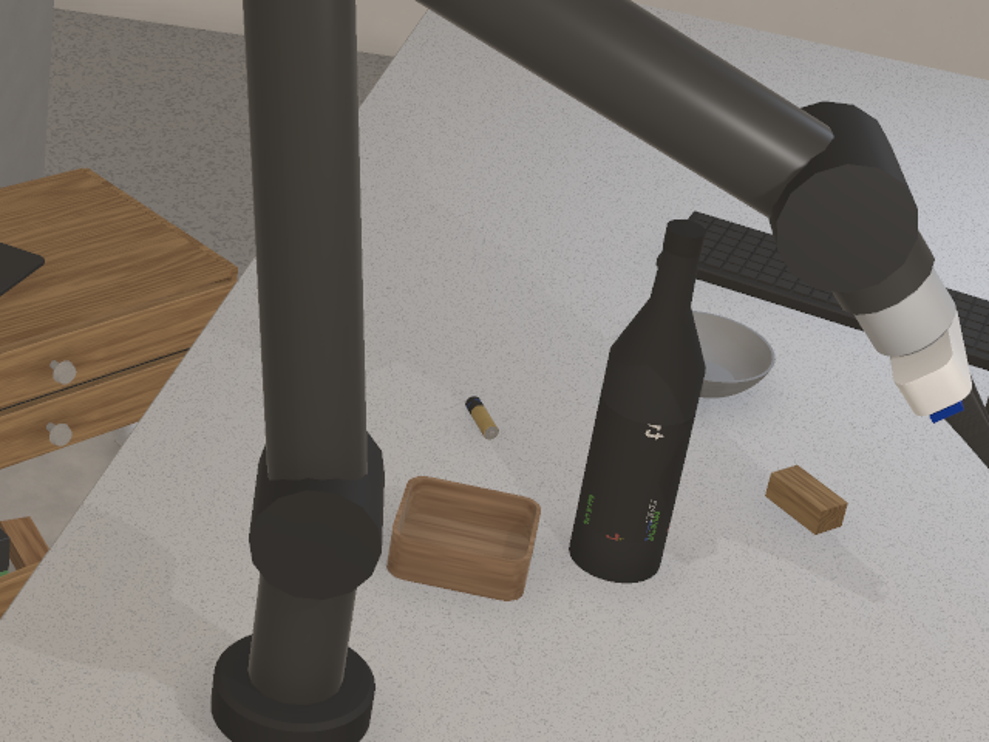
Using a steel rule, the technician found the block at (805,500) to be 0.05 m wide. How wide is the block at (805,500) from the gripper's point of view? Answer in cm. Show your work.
Real size ≈ 5.0 cm (your figure)
So the width is 5.0 cm.
